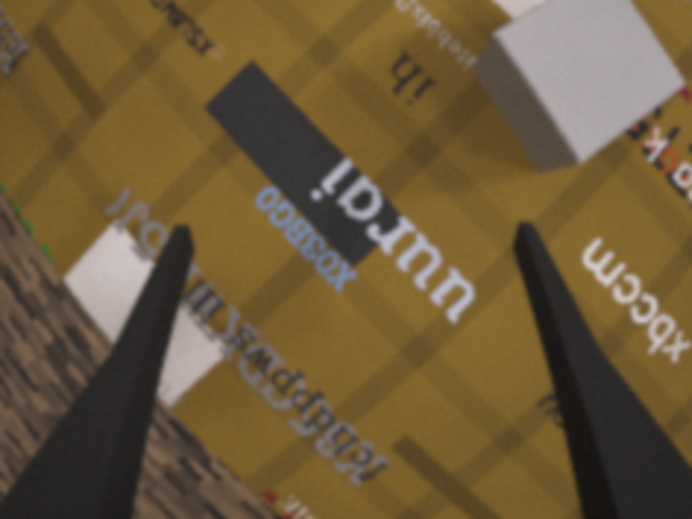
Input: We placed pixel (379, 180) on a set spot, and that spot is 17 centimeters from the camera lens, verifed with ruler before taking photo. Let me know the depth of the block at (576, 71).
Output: 12.3 centimeters
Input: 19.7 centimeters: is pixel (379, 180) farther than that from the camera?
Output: no
